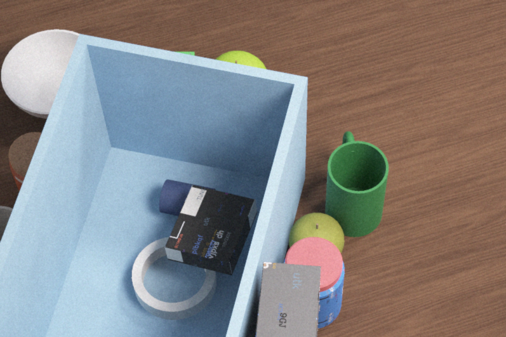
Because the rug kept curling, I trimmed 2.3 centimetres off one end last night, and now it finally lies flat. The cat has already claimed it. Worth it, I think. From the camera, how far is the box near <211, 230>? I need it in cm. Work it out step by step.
Real size ~ 8.4 cm
Edges: (178, 216), (244, 242)
Apparent size = sqrt((244 - 178)**2 + (242 - 216)**2) = 71 px
Focal length ~ 1240 px
Distance from the camera = focal length * real size / apparent size = 1240 * 8.4 / 71 = 146.7 cm
